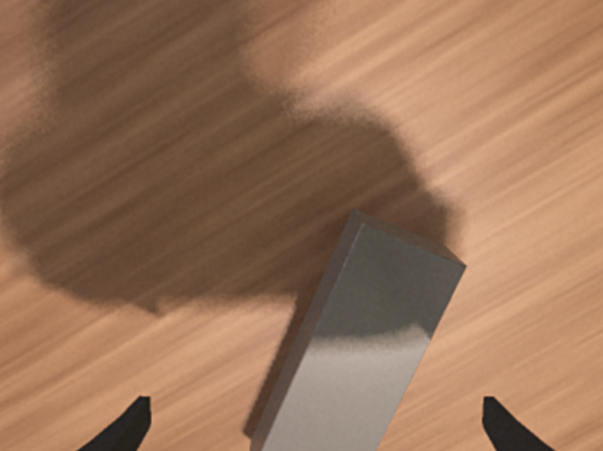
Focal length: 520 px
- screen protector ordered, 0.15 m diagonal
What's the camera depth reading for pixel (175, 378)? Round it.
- 0.22 m
